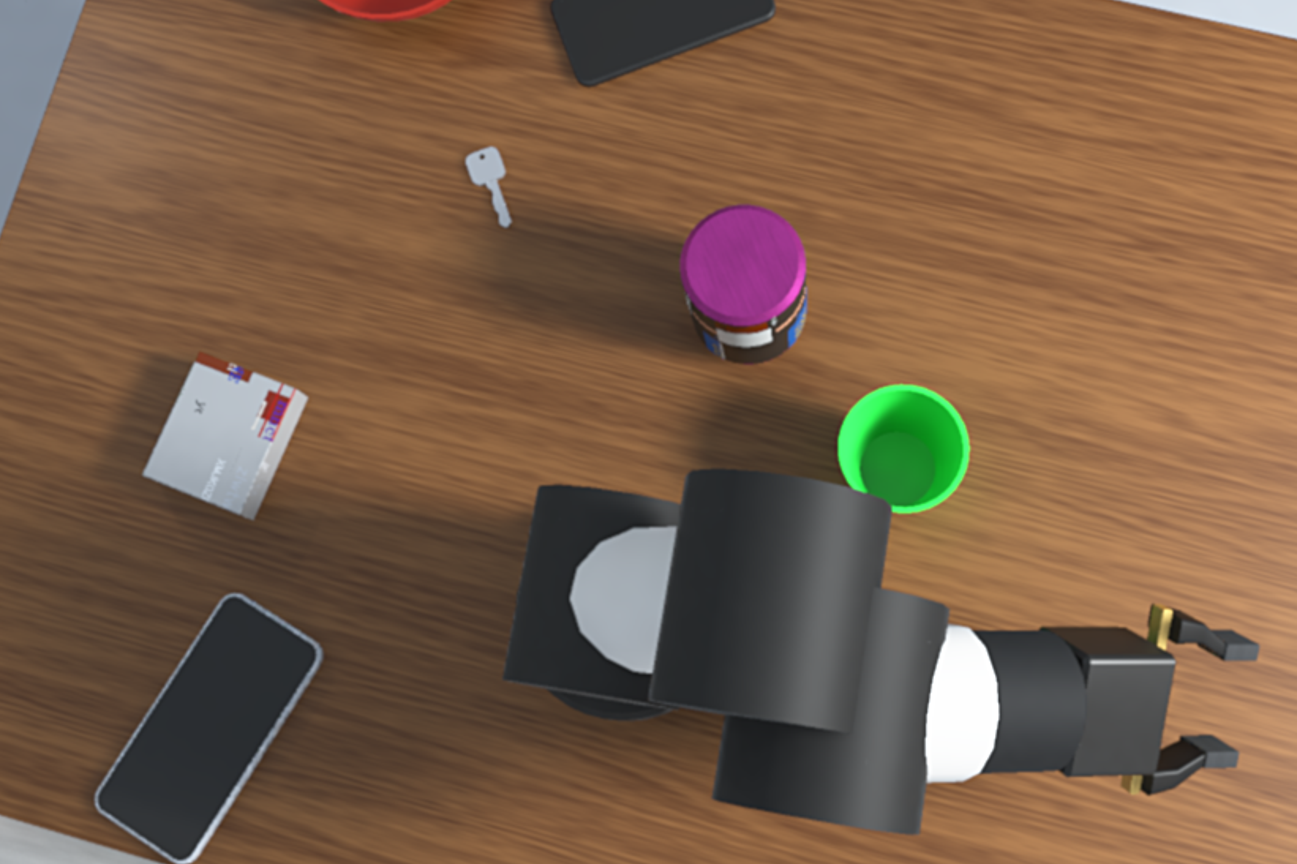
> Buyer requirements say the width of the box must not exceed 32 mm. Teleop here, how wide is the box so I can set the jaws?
76 mm
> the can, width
71 mm
